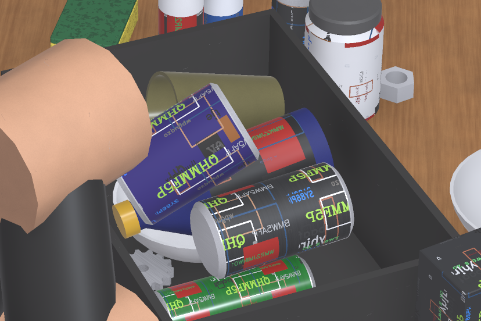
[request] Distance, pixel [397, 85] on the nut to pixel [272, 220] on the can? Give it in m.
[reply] The segment joining pixel [397, 85] on the nut and pixel [272, 220] on the can has a length of 0.36 metres.
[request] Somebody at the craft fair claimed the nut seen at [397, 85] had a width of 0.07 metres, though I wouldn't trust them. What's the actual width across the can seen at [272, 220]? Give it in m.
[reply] Width-wise, the can seen at [272, 220] comes in at 0.06 metres.
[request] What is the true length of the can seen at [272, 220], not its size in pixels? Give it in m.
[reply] The overall length of the can seen at [272, 220] works out to 0.13 metres.
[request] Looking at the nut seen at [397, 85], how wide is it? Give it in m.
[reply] In reality, the nut seen at [397, 85] is 0.03 metres wide.
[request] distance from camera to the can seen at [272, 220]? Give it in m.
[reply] The can seen at [272, 220] sits 2.06 metres from the camera.
